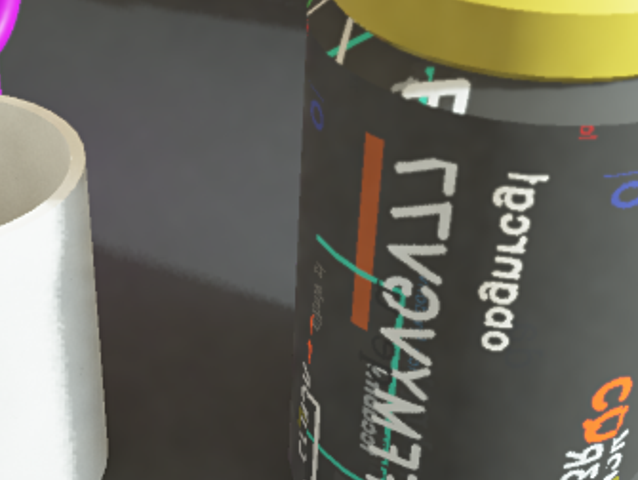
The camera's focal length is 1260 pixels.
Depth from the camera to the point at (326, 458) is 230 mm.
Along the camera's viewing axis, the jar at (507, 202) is 183 mm out.
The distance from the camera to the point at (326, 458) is 230 mm.
